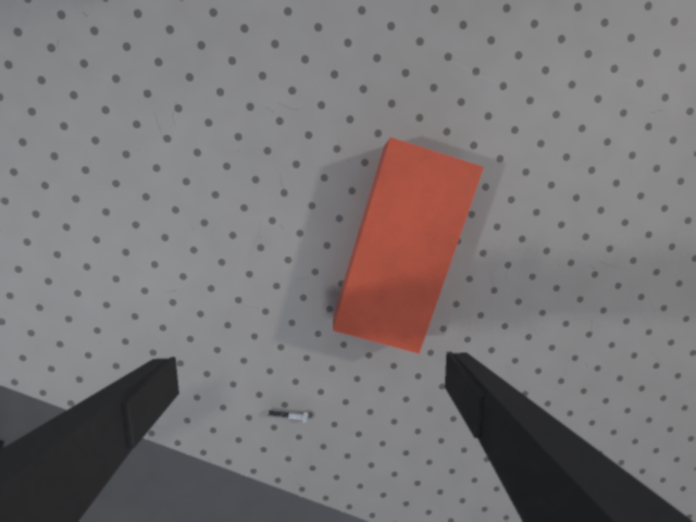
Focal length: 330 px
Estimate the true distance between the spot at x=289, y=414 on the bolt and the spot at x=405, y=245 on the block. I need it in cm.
13.9
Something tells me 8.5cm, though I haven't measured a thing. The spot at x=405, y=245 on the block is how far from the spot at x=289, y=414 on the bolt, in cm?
13.9
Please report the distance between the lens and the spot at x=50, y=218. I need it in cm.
20
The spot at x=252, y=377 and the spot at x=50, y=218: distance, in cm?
15.9
